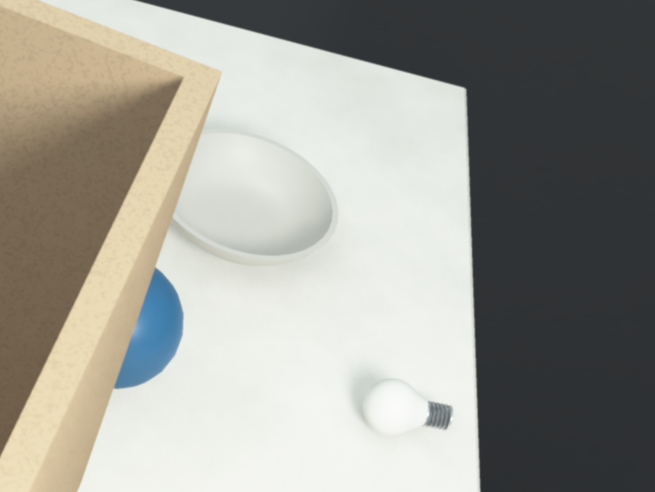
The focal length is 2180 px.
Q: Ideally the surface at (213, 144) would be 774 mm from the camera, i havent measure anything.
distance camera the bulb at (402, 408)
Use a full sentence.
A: In camera coordinates, the bulb at (402, 408) has a depth of 951 mm.
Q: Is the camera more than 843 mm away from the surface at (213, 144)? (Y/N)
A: Y
